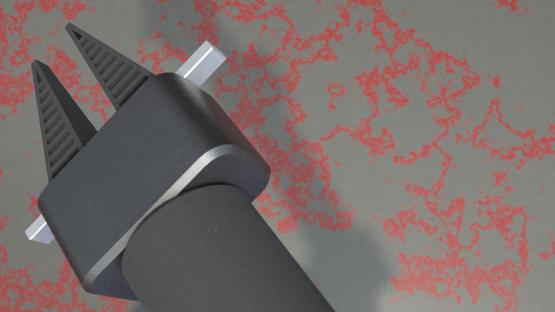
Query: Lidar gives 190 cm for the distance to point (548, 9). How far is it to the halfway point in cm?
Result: 95 cm
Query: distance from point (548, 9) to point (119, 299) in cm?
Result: ~131.4 cm
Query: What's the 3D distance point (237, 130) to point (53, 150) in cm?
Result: ~10.7 cm
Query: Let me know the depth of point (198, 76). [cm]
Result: ~38.7 cm
